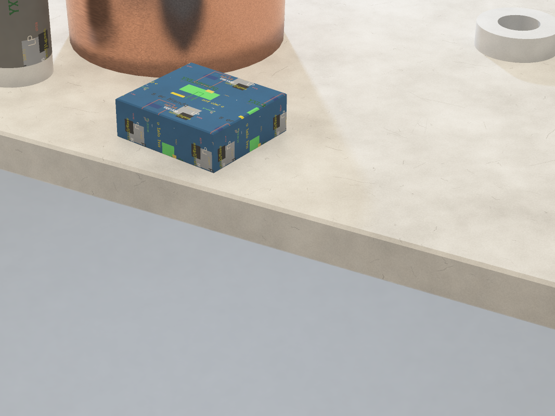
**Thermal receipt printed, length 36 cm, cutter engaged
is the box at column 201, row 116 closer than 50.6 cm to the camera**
no

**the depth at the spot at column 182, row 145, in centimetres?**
80.4

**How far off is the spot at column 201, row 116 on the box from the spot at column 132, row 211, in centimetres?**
158.4

